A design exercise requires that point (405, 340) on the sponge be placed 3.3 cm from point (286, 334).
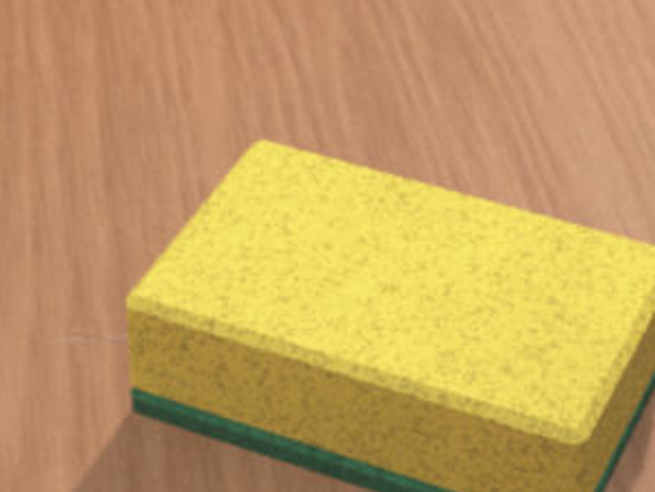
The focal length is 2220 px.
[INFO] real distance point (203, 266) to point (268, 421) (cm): 3.3
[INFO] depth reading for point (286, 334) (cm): 42.1
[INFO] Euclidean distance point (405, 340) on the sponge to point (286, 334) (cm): 2.3
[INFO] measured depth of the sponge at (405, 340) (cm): 42
